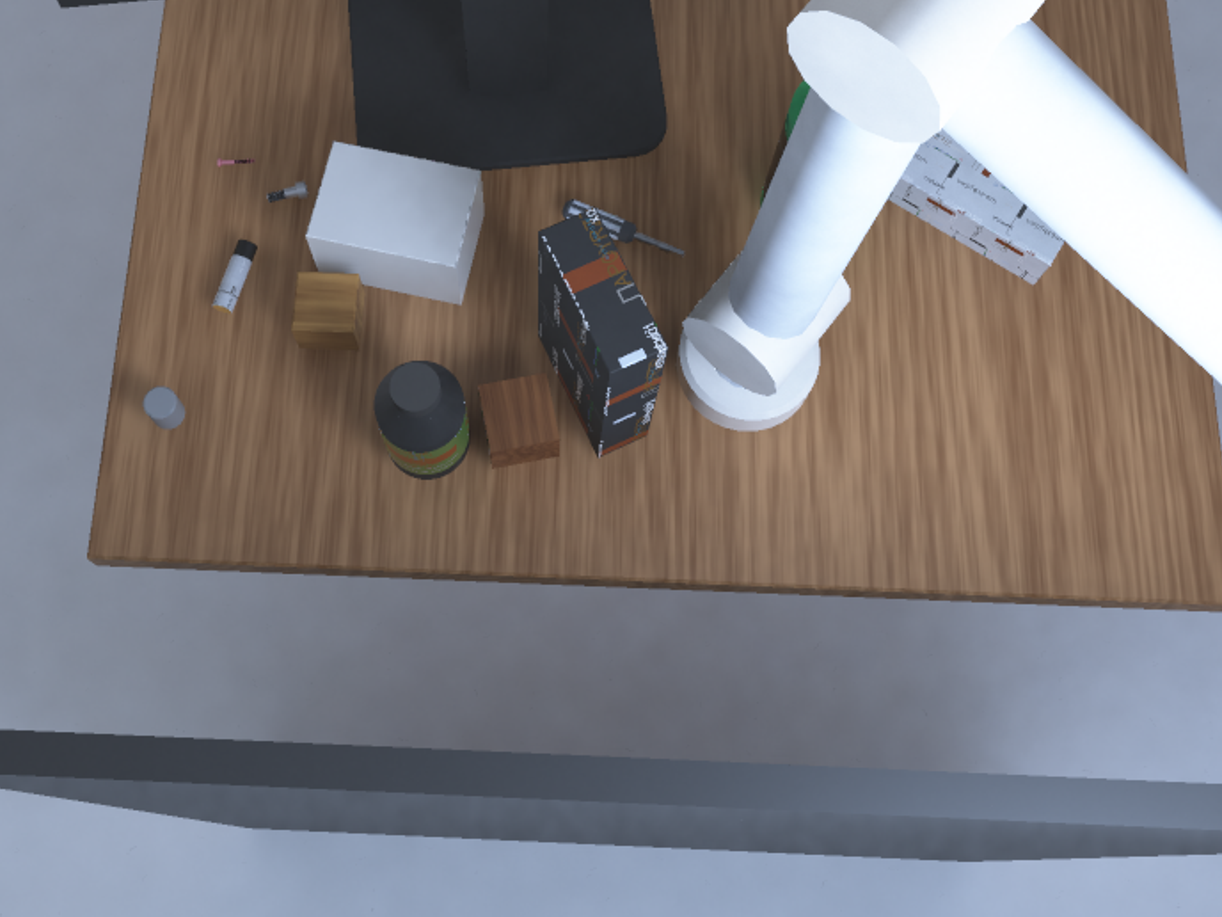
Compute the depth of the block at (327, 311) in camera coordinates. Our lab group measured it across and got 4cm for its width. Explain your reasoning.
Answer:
True span ~ 4.0 cm (as stated)
Endpoints: (294, 308), (362, 313)
Span in the image = sqrt((362 - 294)**2 + (313 - 308)**2) = 68 px
Focal length ~ 1600 px
Distance from the camera = focal length * true span / span in the image = 1600 * 4.0 / 68 = 94.1 cm
